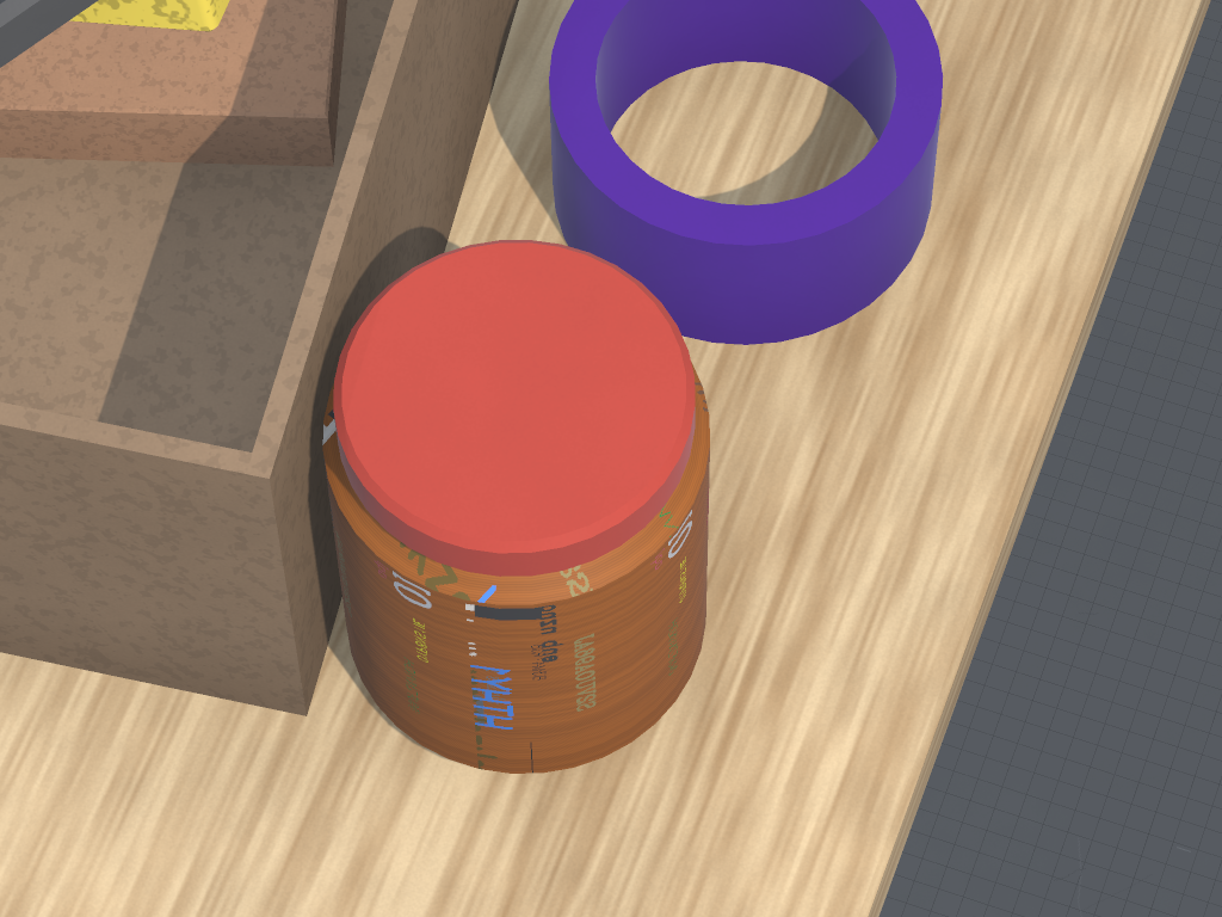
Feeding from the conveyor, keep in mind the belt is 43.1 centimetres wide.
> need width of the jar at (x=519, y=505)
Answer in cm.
8.7 centimetres.
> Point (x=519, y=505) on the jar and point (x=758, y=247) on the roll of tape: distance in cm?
14 centimetres.
